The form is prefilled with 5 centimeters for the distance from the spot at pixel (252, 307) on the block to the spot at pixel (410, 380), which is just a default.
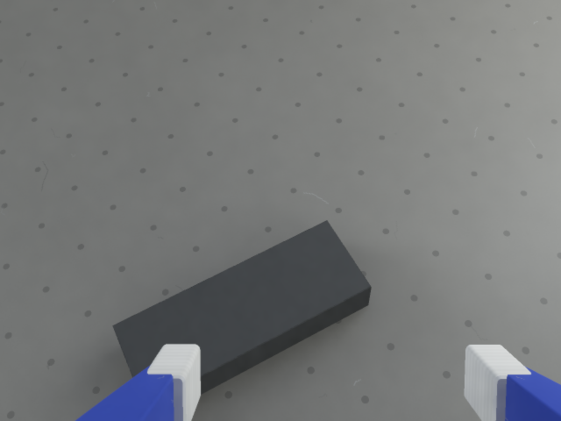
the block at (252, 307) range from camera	26 centimeters
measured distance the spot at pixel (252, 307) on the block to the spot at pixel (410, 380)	8 centimeters
